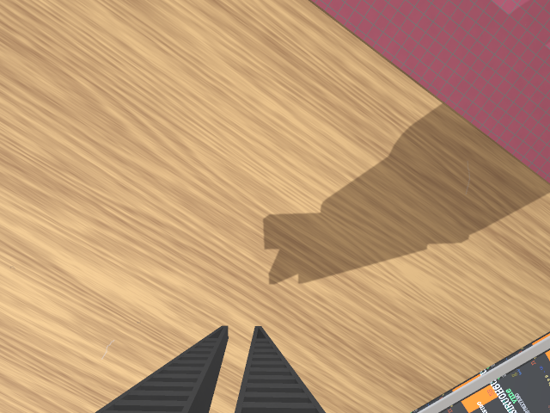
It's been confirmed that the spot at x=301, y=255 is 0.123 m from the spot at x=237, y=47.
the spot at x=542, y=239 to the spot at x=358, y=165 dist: 0.124 m
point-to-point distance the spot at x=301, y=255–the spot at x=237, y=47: 0.123 m
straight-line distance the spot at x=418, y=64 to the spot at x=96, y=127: 1.122 m
